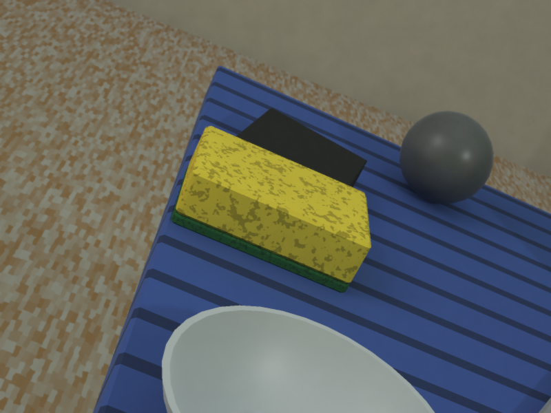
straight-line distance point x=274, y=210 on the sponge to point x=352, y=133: 26.3 cm
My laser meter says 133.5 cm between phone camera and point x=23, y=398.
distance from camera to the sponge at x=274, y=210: 50.2 cm
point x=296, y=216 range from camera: 50.4 cm
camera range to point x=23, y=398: 133.5 cm
